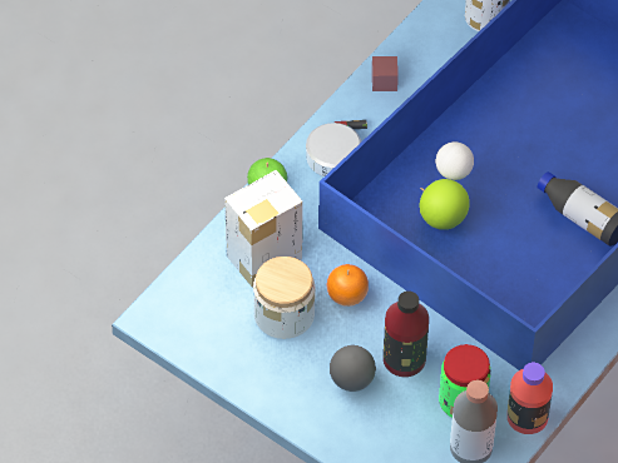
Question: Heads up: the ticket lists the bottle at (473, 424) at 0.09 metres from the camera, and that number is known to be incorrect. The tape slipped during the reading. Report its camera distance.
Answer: The depth is 3.75 metres.

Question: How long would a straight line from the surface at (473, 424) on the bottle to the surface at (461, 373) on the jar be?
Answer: Roughly 0.09 metres.

